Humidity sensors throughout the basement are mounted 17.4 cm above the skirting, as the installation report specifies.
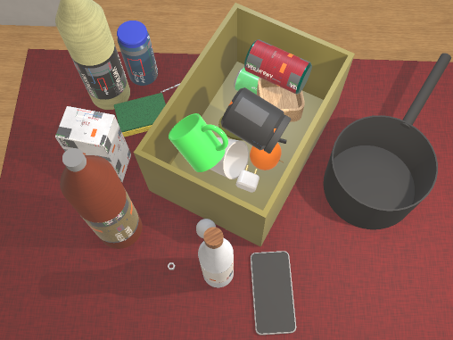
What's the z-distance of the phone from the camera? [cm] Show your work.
Real size ~ 7.4 cm
Opposite edges: (253, 294), (292, 291)
Size in the image = sqrt((292 - 253)**2 + (294 - 291)**2) = 39 px
Focal length ~ 500 px
Distance from the camera = focal length * real size / size in the image = 500 * 7.4 / 39 = 94.9 cm
